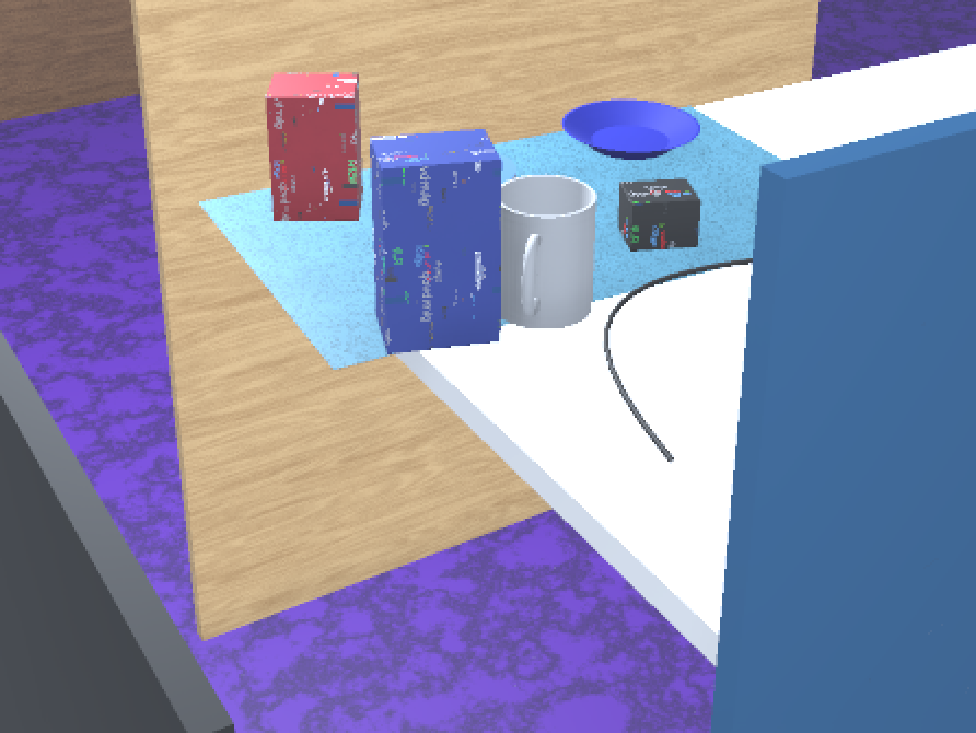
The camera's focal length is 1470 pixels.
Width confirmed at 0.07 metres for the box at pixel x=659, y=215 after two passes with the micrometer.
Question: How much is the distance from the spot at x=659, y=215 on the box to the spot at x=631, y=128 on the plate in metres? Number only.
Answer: 0.28

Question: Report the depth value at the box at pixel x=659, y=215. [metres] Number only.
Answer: 1.3

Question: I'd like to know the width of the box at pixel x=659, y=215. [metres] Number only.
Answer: 0.07

